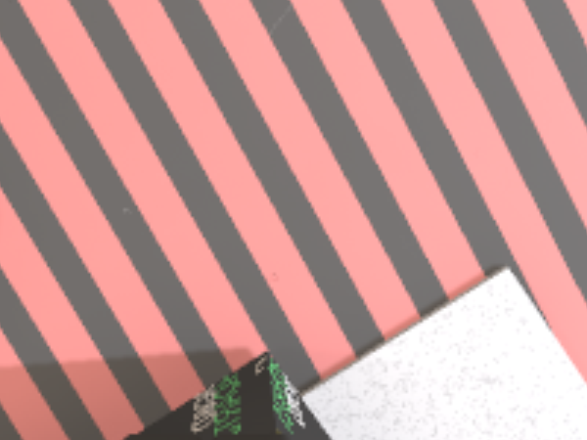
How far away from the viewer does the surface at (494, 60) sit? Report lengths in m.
0.312 meters
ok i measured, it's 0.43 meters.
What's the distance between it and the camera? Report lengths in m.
0.43 meters
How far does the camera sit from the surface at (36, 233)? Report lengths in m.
0.437 meters
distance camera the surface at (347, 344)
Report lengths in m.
0.461 meters
